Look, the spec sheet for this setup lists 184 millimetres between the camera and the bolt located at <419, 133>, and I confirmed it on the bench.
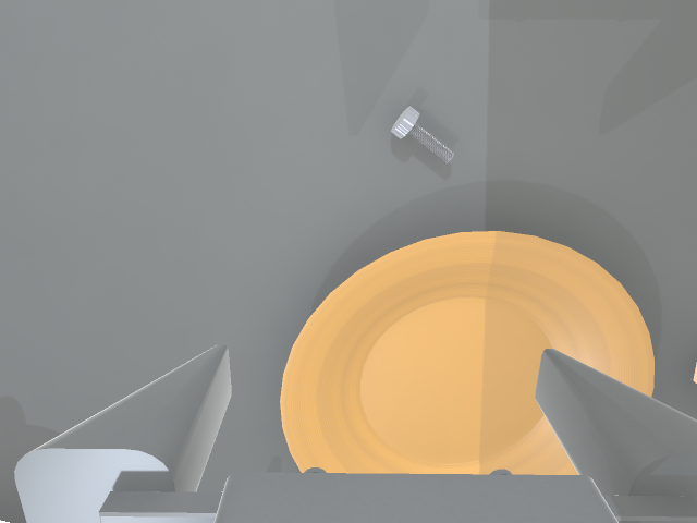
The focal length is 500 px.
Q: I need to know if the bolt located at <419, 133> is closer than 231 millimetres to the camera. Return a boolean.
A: true
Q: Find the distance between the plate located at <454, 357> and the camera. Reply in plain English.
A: 224 millimetres.
